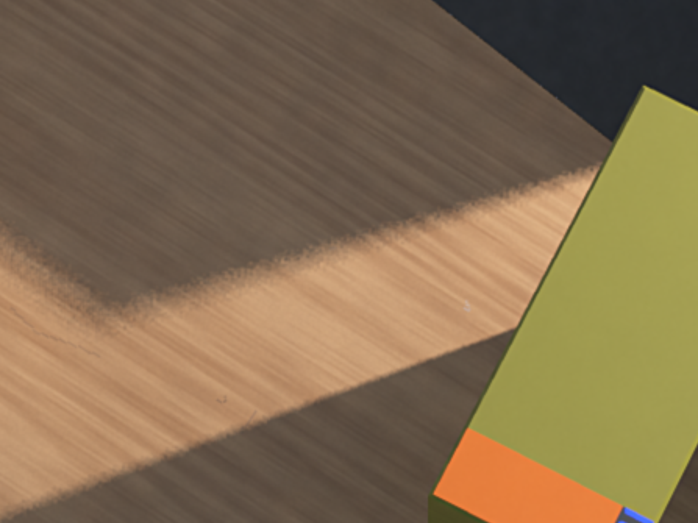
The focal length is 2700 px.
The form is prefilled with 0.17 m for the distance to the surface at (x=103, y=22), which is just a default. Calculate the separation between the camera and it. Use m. 0.721
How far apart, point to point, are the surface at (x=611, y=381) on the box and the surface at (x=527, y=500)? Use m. 0.028
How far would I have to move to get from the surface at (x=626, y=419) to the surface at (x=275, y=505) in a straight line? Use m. 0.195
